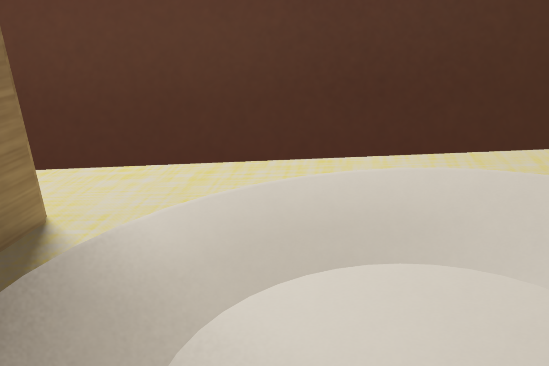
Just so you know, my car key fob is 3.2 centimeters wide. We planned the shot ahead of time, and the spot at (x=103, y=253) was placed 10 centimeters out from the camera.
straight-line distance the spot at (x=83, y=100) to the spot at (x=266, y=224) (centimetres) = 27.4
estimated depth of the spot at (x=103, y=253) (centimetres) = 10
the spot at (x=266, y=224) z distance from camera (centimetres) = 11.5
